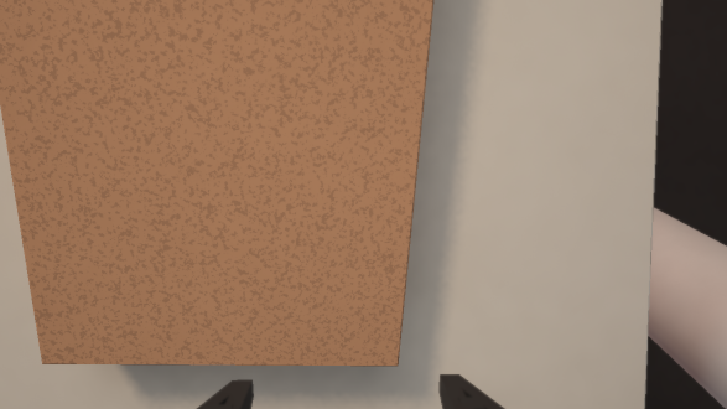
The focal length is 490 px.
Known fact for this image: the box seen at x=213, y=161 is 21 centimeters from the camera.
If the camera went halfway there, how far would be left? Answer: 10.5 centimeters.
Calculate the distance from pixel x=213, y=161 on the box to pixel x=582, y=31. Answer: 19 centimeters.
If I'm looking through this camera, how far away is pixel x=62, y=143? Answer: 20.4 centimeters.
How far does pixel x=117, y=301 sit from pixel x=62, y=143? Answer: 7.4 centimeters.
